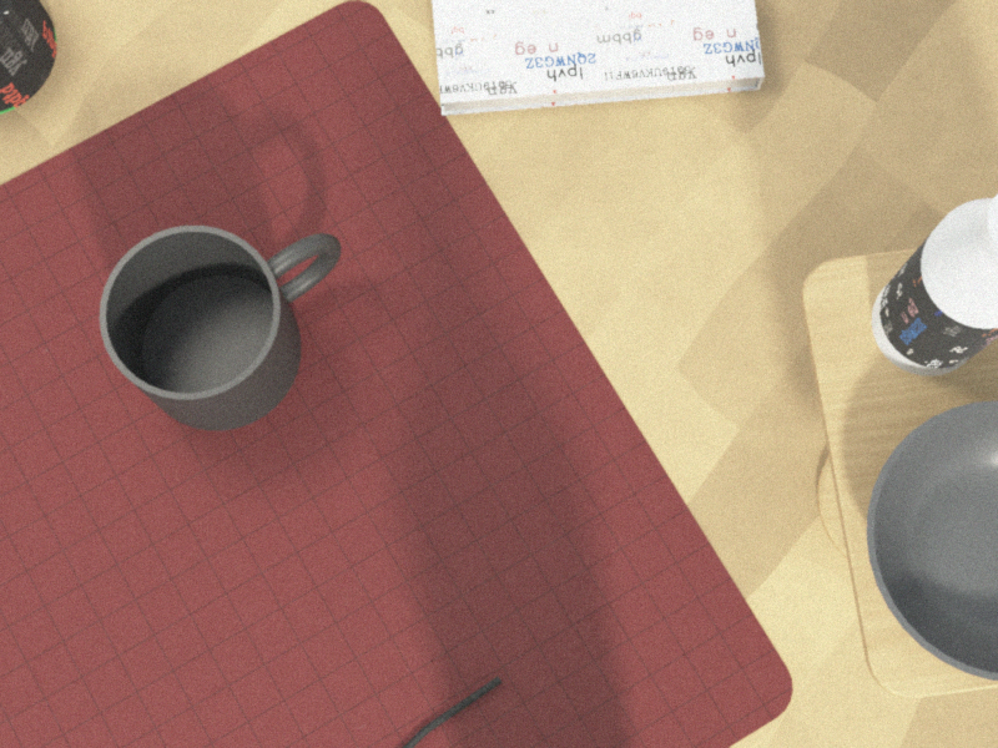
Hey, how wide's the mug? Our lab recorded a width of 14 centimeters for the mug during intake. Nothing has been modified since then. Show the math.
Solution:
Real size = 14.0 cm (your figure)
No estimate is needed, so the answer is 14.0 cm.
